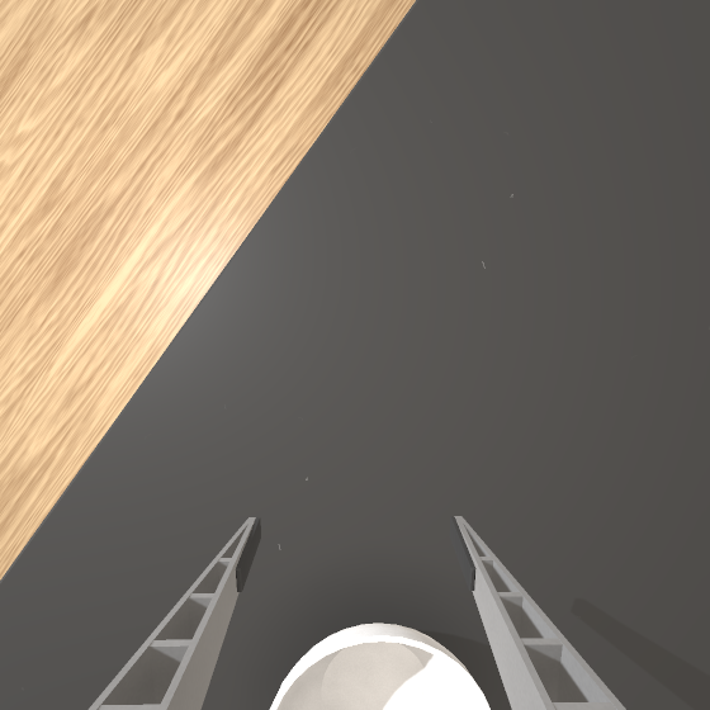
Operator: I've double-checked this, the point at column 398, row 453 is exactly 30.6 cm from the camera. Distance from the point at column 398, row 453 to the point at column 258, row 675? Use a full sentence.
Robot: A straight line from the point at column 258, row 675 to the point at column 398, row 453 would be 19.7 cm long.
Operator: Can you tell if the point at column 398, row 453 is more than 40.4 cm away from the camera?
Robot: No
